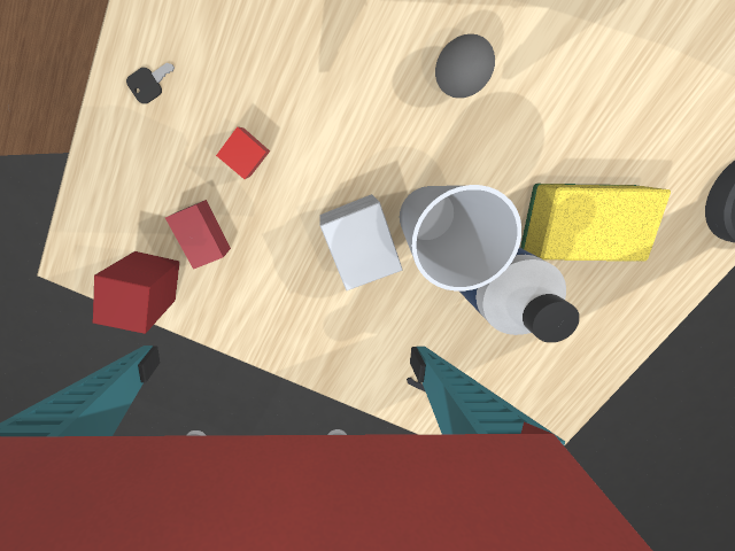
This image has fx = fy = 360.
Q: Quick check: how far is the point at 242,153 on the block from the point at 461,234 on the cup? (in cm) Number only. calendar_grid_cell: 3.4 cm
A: 19.7
